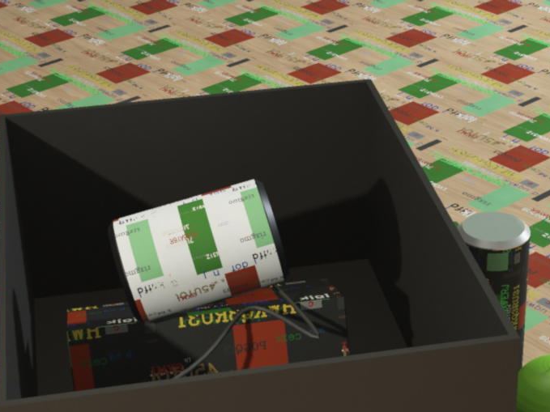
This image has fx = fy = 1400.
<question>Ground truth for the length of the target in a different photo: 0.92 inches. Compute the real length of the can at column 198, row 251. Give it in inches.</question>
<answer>It comes to about 4.3 inches.</answer>
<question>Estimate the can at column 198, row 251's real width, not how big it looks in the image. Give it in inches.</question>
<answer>About 2.8 inches.</answer>
